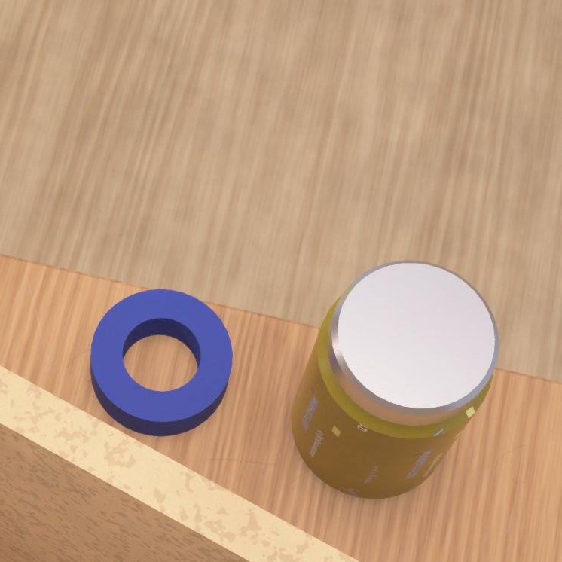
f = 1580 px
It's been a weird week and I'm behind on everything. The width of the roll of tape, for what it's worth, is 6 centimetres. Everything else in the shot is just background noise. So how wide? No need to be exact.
6 centimetres.
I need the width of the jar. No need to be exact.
6 centimetres.
